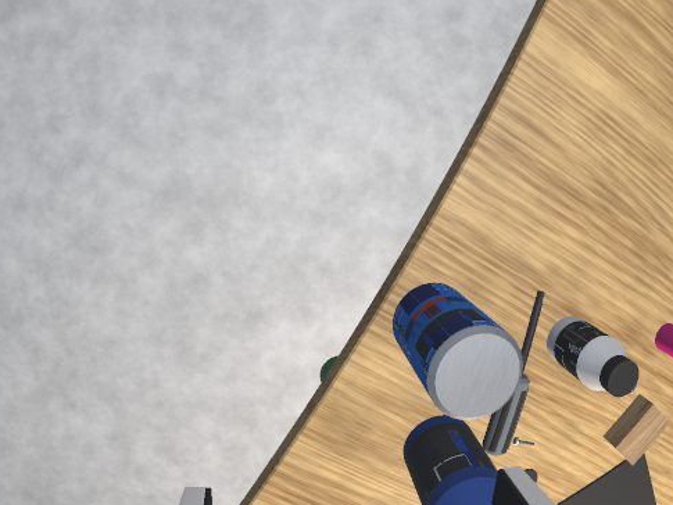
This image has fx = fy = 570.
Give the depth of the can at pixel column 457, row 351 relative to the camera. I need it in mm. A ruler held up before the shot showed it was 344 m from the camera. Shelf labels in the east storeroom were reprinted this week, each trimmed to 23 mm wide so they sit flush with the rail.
That 344 m doesn't fit this picture. I'd estimate 344 mm.
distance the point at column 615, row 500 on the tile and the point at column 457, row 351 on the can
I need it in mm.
363 mm
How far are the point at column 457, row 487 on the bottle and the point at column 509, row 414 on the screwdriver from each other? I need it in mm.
109 mm
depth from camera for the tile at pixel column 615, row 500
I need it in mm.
530 mm
